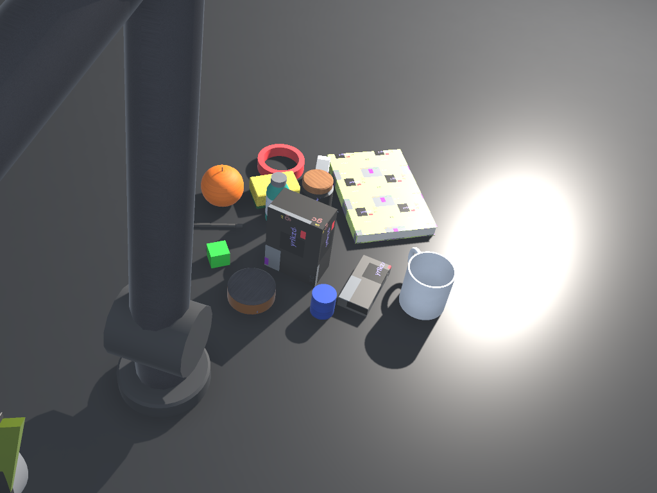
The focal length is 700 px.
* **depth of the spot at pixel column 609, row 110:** 179 cm
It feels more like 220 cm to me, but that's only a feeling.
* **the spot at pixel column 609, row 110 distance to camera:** 179 cm
